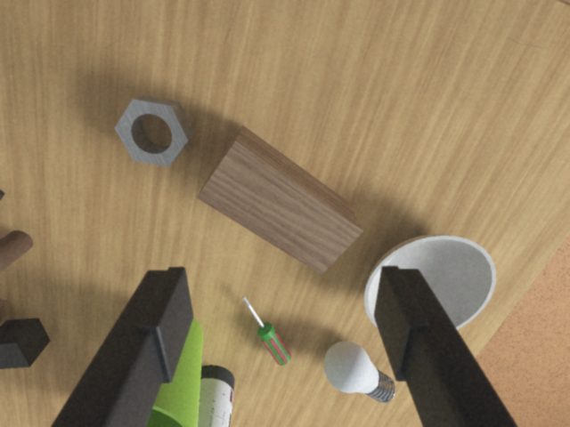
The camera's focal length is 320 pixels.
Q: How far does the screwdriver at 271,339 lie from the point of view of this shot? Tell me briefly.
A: Somewhere near 11.3 inches.
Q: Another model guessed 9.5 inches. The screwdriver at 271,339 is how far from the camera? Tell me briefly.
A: 11.3 inches or so.
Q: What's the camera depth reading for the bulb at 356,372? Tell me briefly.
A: 10.8 inches or so.
